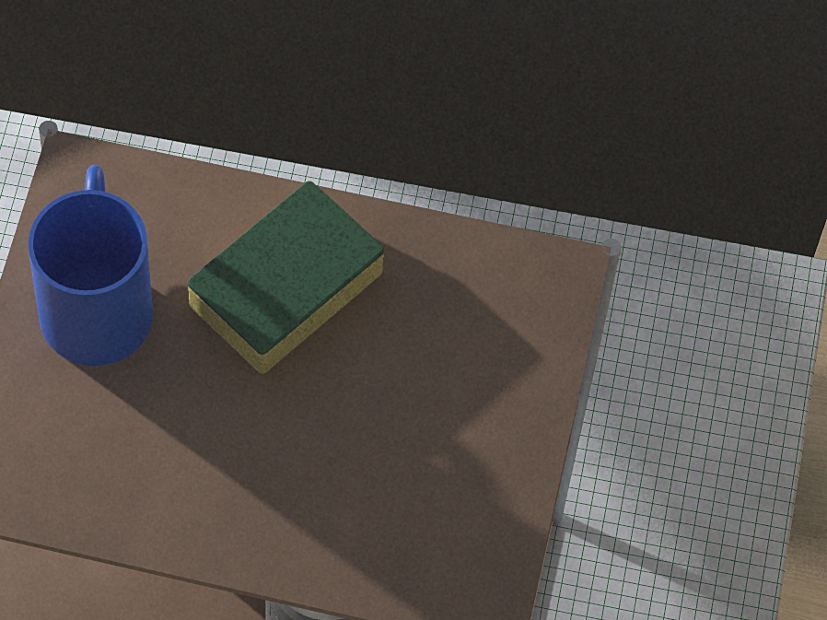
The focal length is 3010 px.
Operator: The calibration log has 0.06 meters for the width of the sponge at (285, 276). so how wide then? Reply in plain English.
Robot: Measured across, the sponge at (285, 276) comes to 0.06 meters.
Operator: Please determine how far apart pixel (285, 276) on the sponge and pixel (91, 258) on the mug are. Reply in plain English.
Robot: The straight-line distance between pixel (285, 276) on the sponge and pixel (91, 258) on the mug is 0.1 meters.
